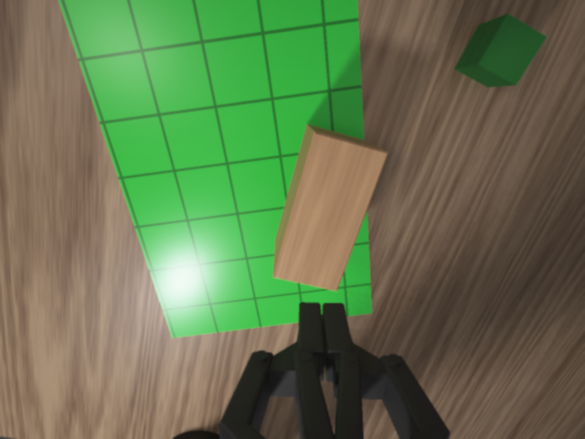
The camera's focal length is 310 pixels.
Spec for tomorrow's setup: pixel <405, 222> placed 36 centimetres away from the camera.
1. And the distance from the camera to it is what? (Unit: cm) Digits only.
28.8
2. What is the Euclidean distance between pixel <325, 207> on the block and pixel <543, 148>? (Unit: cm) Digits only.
20.9
